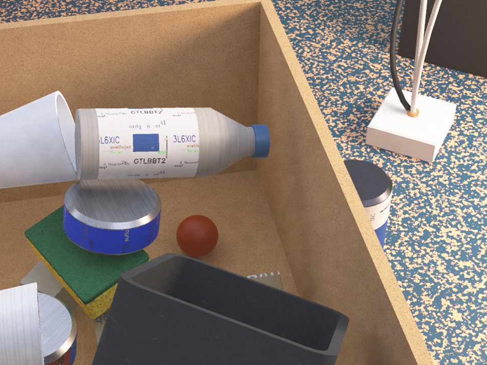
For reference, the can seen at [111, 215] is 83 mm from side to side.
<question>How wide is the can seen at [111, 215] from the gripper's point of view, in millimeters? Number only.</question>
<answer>83</answer>
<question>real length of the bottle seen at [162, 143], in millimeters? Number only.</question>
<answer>172</answer>
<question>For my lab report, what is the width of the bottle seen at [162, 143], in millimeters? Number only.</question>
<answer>60</answer>
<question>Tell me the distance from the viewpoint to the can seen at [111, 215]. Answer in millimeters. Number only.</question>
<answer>827</answer>
